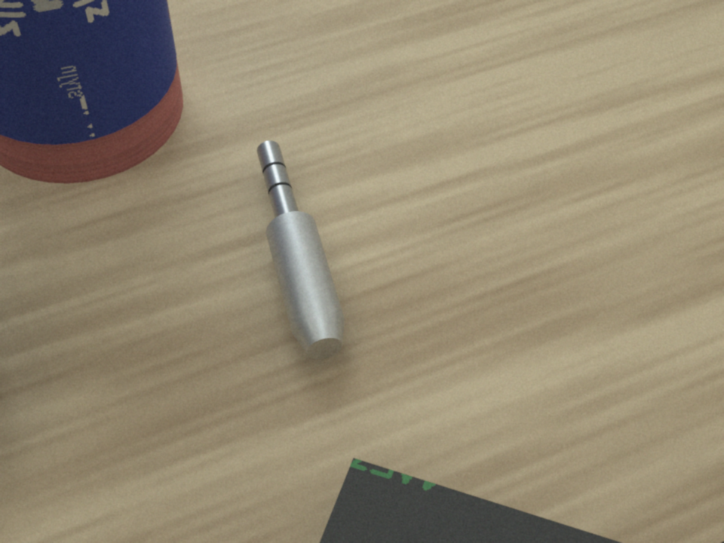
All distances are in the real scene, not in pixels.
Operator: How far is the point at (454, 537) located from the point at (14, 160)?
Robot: approx. 6.2 inches
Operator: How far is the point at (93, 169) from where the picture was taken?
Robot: approx. 11.6 inches
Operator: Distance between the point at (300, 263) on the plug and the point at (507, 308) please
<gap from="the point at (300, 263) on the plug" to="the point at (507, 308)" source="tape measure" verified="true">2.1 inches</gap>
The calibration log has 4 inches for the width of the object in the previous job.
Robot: 2.1 inches
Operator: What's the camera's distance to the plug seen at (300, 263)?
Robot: approx. 10.4 inches
